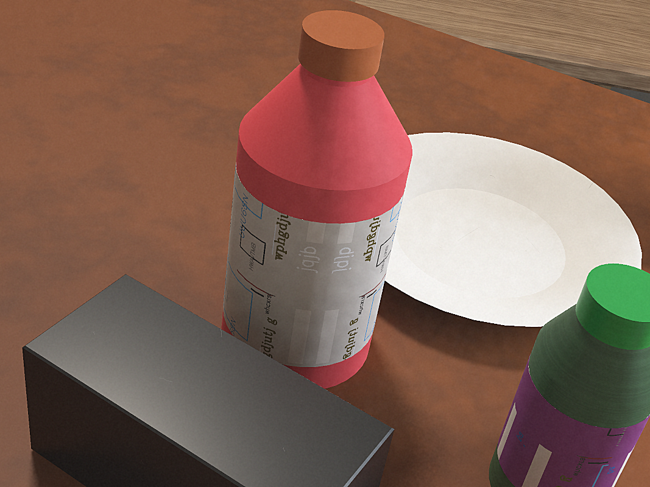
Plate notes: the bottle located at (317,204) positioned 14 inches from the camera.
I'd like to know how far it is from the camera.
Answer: 14 inches.
